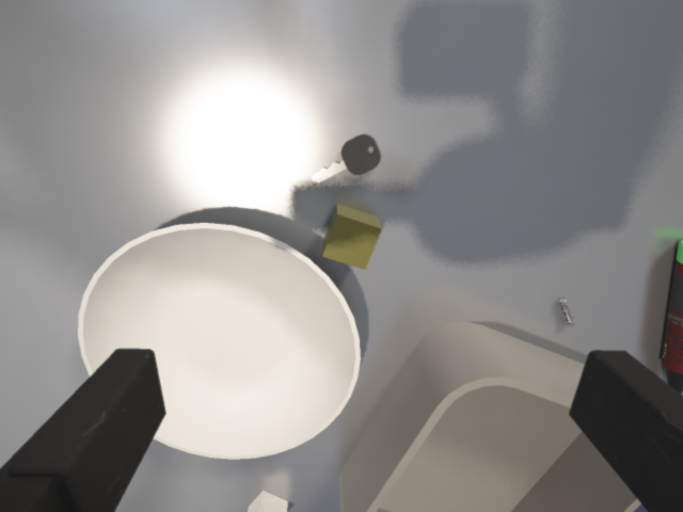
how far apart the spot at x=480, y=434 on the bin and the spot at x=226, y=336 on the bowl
Close to 8.4 inches.
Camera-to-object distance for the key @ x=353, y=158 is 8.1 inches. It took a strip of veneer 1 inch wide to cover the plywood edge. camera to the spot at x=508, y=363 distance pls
8.4 inches from the camera.
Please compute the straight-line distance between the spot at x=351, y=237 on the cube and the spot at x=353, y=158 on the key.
Straight line: 1.8 inches.
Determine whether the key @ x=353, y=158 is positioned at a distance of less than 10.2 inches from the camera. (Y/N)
Y
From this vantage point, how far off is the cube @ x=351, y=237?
The depth is 7.8 inches.
